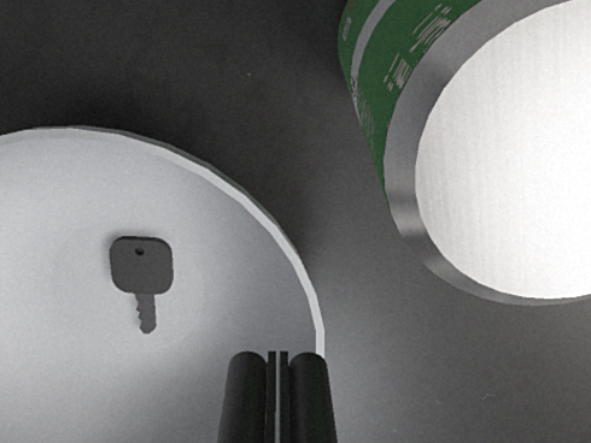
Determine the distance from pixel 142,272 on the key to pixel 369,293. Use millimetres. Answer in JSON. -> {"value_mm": 97}
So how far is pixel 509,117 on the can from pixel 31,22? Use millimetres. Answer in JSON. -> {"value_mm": 184}
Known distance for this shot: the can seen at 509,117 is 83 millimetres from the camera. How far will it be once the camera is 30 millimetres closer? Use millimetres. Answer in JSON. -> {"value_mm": 53}
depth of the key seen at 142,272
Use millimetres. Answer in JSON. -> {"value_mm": 244}
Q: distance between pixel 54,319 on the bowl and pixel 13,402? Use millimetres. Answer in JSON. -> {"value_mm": 42}
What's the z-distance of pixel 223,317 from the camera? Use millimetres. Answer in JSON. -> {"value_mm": 257}
